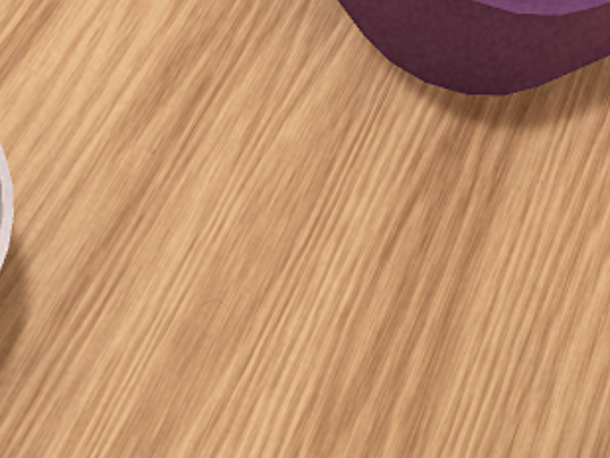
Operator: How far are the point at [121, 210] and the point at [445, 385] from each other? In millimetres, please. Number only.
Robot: 116
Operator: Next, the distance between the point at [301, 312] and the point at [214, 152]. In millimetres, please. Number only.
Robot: 64
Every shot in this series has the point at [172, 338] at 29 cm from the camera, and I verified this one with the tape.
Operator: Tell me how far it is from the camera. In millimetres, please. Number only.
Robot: 290
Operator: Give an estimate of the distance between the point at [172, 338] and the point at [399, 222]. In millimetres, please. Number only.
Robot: 90
